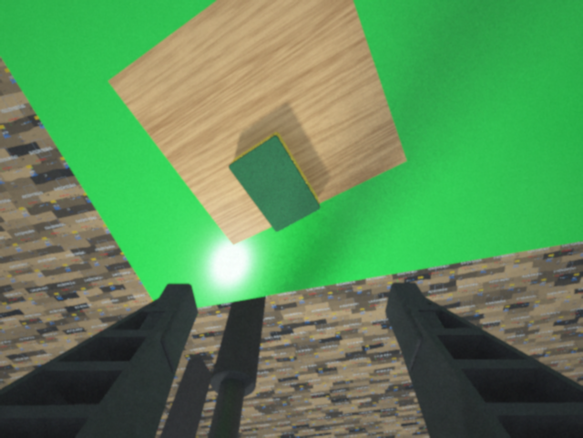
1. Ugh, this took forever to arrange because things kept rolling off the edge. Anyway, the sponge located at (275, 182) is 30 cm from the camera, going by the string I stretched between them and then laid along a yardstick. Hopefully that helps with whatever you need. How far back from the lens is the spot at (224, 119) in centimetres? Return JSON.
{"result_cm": 29.9}
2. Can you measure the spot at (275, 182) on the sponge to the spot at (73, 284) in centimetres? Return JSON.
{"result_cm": 191.1}
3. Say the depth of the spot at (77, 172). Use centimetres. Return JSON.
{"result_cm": 32.7}
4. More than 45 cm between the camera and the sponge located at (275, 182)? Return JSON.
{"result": false}
